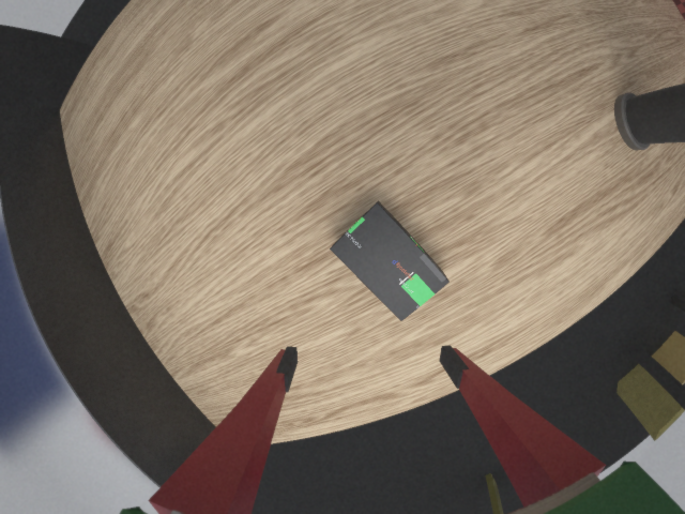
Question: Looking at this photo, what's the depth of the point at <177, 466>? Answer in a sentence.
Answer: It's roughly 33.3 centimetres from the lens.

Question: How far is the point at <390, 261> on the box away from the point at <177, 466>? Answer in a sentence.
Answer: I'd say 54.7 centimetres.

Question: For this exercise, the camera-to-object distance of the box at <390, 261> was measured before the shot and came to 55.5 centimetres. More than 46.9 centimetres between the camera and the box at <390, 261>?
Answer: yes

